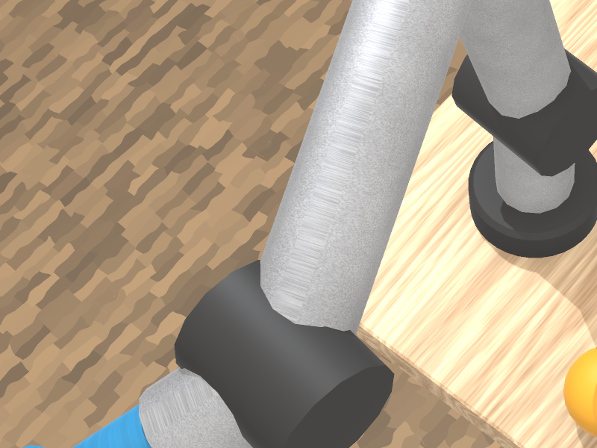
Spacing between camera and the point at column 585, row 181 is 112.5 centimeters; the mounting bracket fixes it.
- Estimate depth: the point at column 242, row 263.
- Depth: 226.4 centimeters.
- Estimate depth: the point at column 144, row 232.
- The camera is 232.5 centimeters from the point at column 144, row 232.
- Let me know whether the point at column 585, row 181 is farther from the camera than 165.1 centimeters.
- Nope.
